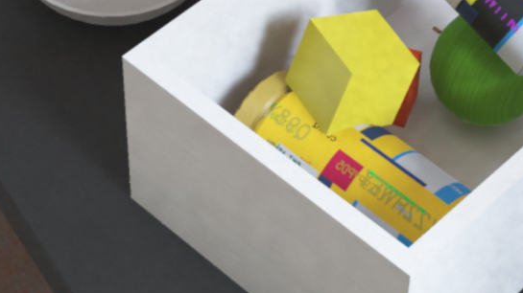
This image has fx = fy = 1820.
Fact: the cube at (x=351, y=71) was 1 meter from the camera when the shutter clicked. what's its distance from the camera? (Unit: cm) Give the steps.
Distance from the camera = 100.0 cm (from the question)
Answer: 100.0 cm
